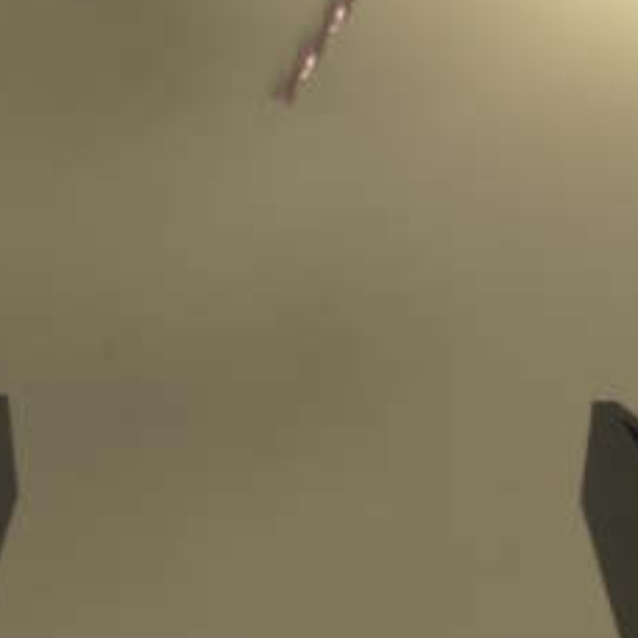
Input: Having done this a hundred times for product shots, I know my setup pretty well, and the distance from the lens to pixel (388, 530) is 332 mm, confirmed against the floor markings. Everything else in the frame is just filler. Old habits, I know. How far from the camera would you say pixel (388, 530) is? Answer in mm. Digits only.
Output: 332
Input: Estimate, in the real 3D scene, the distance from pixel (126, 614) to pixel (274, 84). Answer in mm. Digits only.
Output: 156
